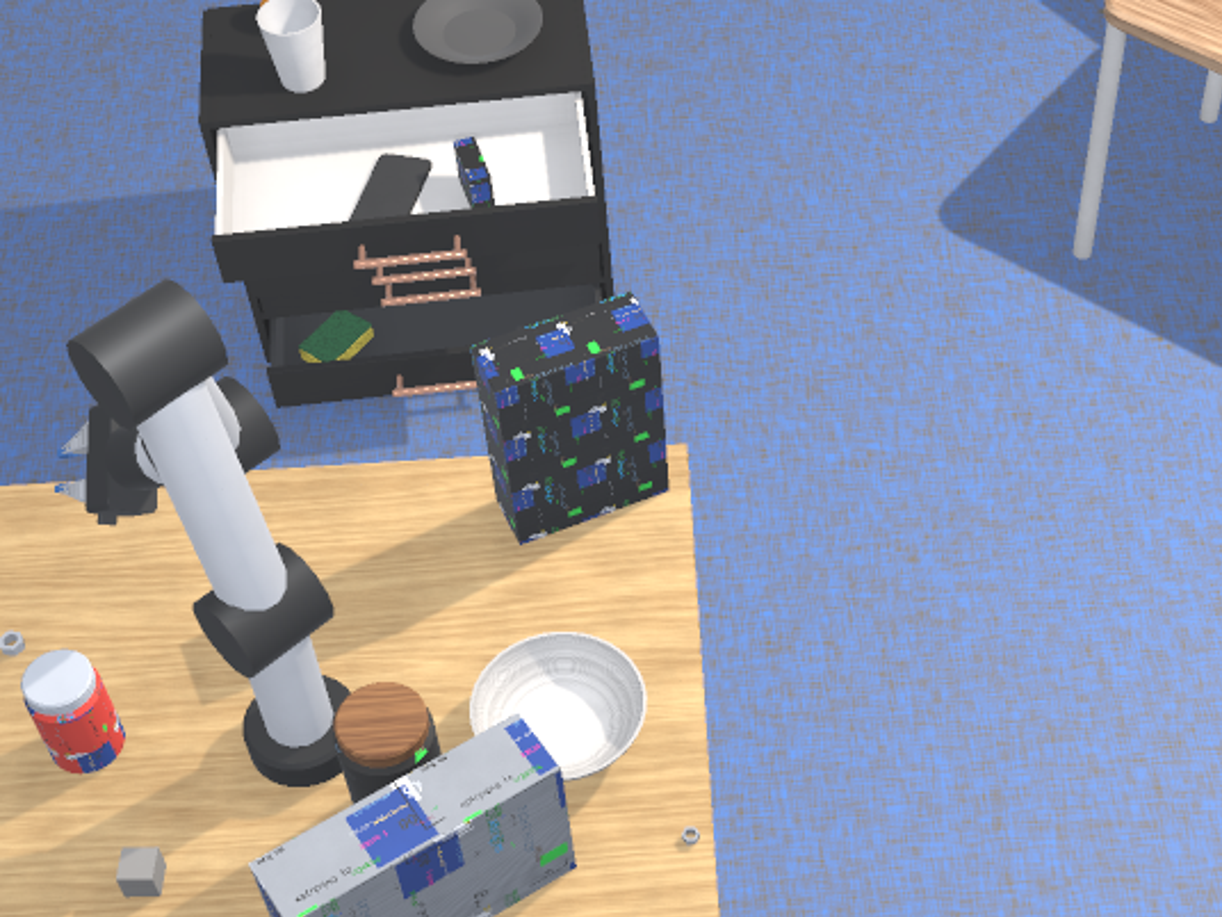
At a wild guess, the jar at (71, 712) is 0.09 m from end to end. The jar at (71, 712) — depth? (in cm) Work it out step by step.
Physical size ≈ 10.9 cm
Opposite edges: (44, 654), (100, 766)
Size in pixels = √((100 - 44)² + (766 - 654)²) = 125 px
Focal length ≈ 2110 px
Depth = focal length × physical size / size in pixels = 2110 × 10.9 / 125 = 184.0 cm
